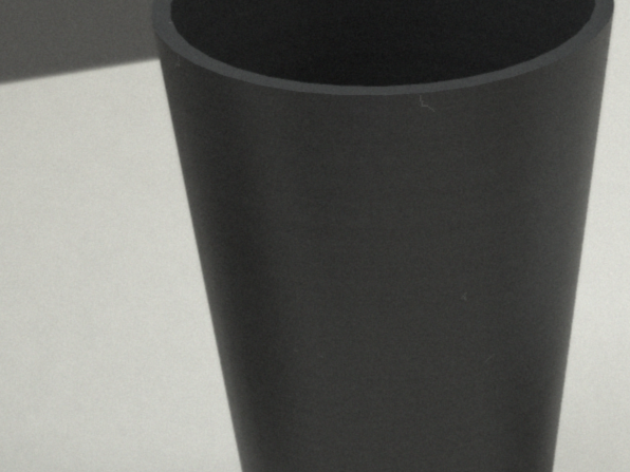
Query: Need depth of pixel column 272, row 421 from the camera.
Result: That's 31.9 centimetres.
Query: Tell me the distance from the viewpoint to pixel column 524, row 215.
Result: 29.4 centimetres, roughly.
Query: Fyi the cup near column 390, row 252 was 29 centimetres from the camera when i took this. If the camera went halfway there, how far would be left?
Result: It works out to 14.5 centimetres.
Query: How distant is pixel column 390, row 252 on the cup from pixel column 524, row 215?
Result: It comes to 2.2 centimetres.
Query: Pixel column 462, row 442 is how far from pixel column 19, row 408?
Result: 13 centimetres
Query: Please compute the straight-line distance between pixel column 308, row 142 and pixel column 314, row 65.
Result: It comes to 6.4 centimetres.
